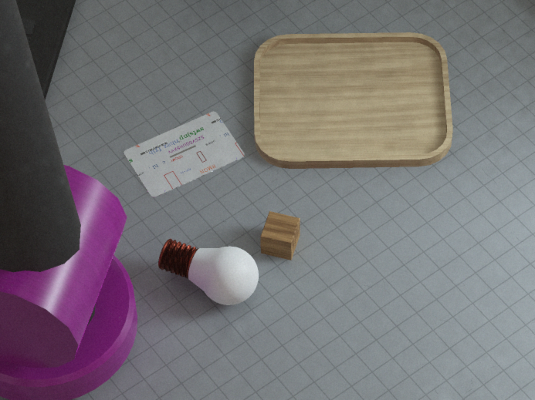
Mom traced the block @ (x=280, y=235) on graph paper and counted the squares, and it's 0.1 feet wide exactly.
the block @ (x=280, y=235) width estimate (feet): 0.1
